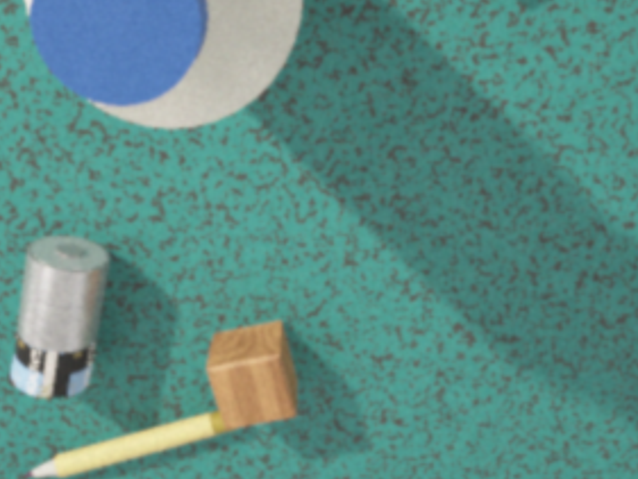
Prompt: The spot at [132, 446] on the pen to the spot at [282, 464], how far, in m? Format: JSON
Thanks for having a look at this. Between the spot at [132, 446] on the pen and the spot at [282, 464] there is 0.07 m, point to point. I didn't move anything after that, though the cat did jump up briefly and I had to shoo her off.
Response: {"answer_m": 0.07}

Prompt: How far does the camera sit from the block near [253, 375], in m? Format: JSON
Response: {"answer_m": 0.33}

